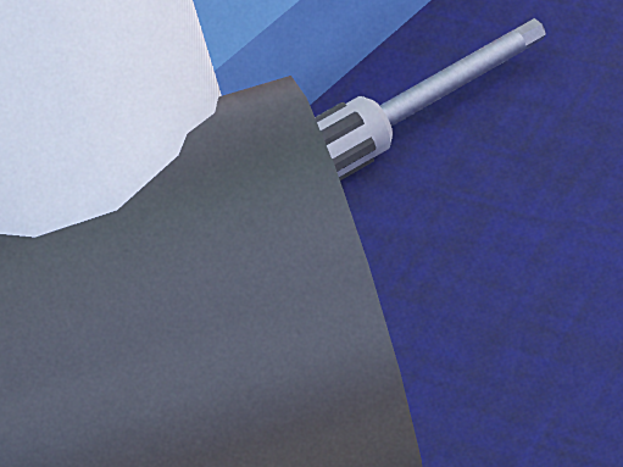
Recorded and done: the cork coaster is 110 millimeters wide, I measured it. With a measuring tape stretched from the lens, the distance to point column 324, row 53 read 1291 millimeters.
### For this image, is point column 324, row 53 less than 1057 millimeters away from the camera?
no

